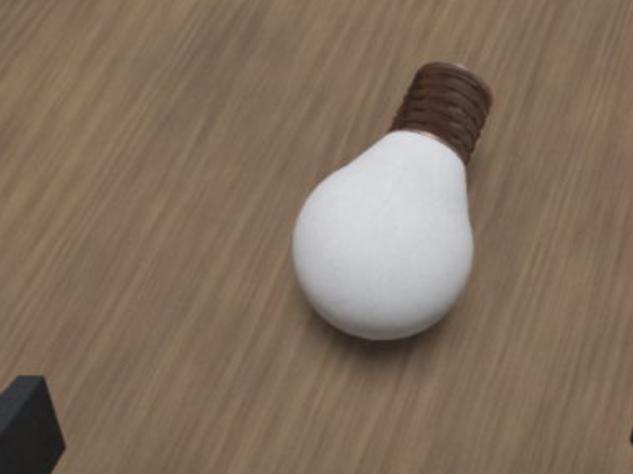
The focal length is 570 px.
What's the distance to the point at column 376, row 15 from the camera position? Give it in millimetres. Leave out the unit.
216
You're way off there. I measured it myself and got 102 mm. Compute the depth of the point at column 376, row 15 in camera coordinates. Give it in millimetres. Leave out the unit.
102
